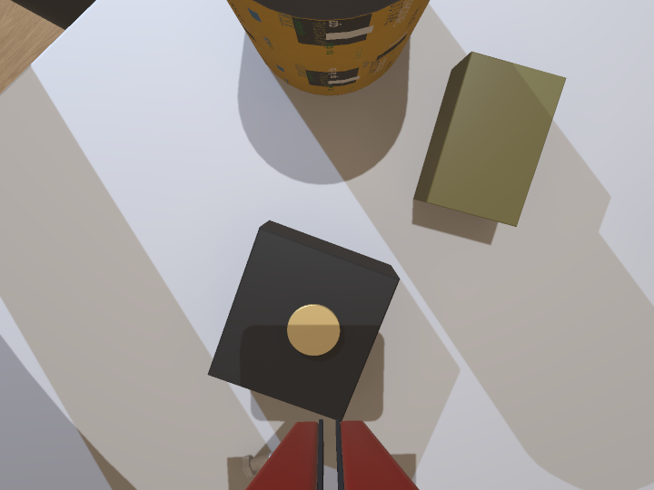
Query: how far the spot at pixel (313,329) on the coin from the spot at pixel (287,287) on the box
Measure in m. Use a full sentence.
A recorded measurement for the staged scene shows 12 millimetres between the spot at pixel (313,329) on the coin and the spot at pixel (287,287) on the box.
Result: The distance from the spot at pixel (313,329) on the coin to the spot at pixel (287,287) on the box is 0.012 meters.
